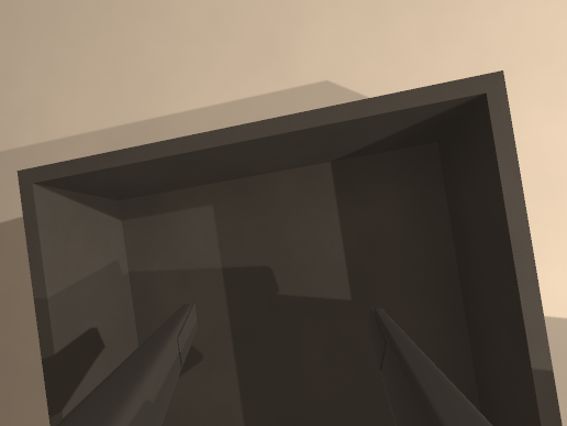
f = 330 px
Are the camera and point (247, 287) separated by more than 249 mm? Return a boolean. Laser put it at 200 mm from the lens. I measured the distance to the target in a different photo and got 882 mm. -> False.
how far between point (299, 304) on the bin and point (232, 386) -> 67 mm.
